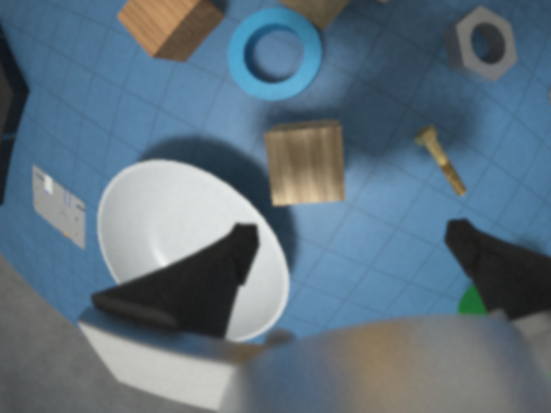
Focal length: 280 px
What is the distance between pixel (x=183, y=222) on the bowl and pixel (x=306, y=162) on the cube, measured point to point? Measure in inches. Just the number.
4.2
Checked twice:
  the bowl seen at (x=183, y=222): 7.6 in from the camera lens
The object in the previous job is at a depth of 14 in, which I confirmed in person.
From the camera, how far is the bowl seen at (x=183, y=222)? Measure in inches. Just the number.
7.6
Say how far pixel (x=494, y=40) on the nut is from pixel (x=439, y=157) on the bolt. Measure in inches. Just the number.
3.2
